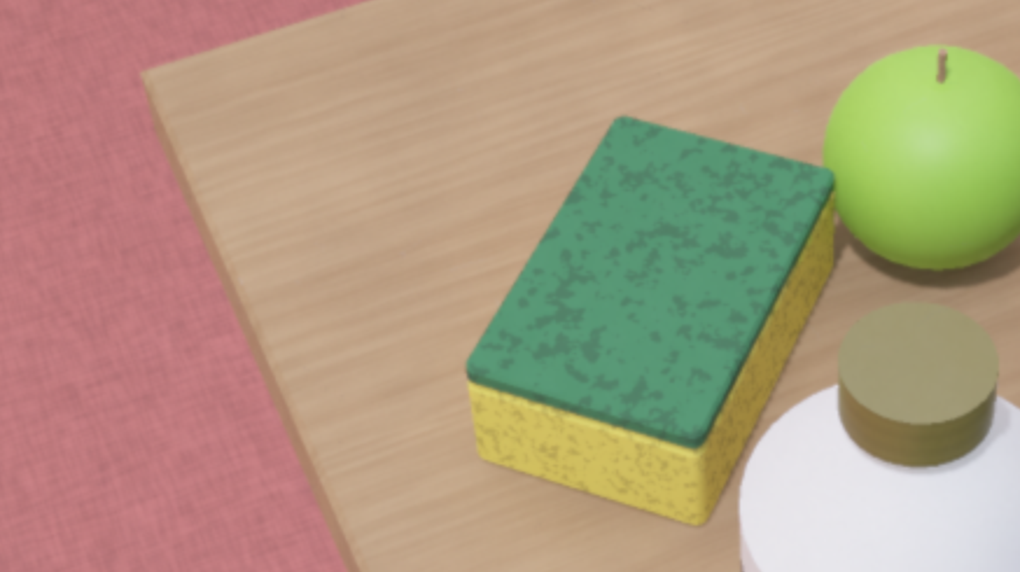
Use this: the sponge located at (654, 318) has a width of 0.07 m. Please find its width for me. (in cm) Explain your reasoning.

Actual size = 7.0 cm (given)
Answer: 7.0 cm
